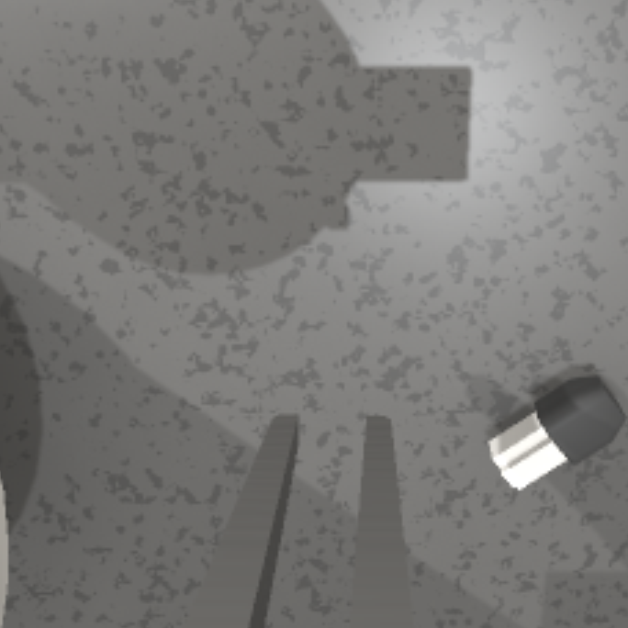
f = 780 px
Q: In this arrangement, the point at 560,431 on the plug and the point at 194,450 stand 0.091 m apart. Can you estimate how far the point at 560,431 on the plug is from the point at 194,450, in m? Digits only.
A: 0.091
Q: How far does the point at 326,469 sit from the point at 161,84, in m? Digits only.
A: 0.105
